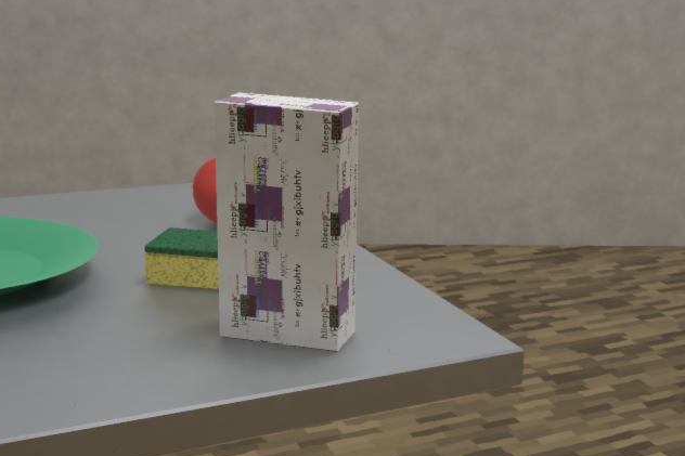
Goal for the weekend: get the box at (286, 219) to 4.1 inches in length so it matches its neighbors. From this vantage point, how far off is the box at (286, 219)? Around 30.3 inches
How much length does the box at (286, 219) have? Around 6.9 inches
